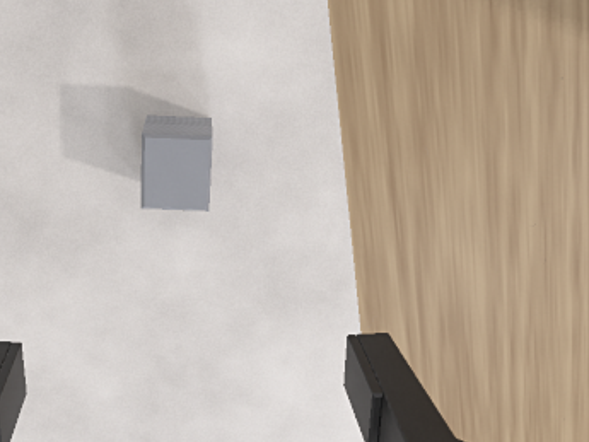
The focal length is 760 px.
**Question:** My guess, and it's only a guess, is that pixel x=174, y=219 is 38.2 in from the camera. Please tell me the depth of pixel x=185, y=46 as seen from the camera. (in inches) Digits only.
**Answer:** 11.2

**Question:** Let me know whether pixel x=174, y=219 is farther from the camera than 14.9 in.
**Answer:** nope

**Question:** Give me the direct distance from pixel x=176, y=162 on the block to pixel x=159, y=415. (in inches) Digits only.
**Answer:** 5.2

